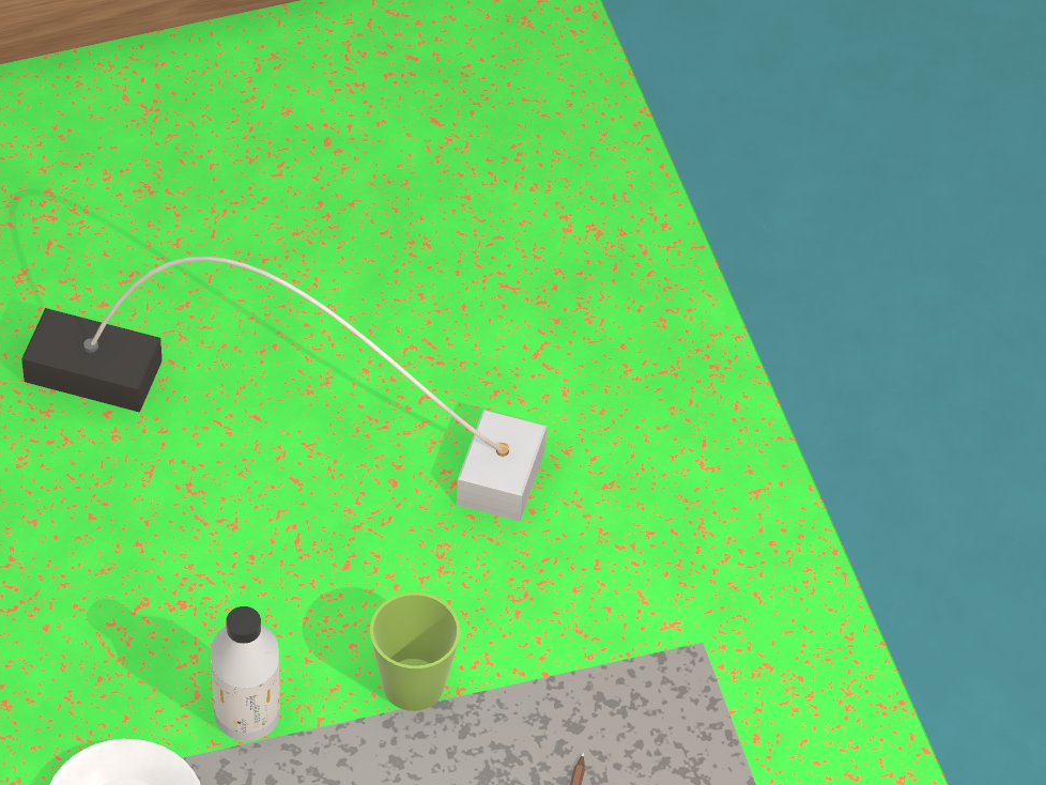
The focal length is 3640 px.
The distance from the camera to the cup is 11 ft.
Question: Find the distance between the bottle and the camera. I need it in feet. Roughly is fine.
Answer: 11 ft

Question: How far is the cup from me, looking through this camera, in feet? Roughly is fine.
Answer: 11 ft

